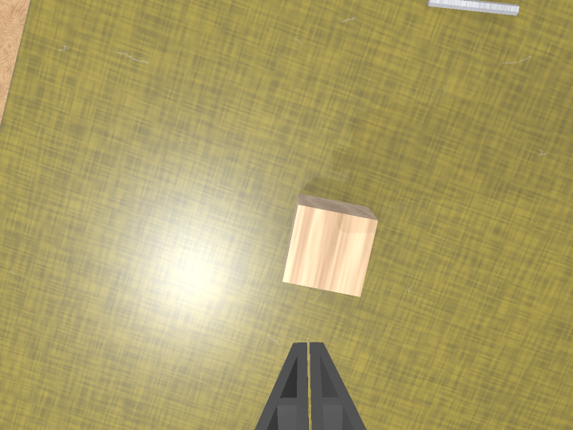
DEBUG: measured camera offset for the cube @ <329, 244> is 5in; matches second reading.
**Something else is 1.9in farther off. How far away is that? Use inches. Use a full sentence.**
It works out to 6.9in.

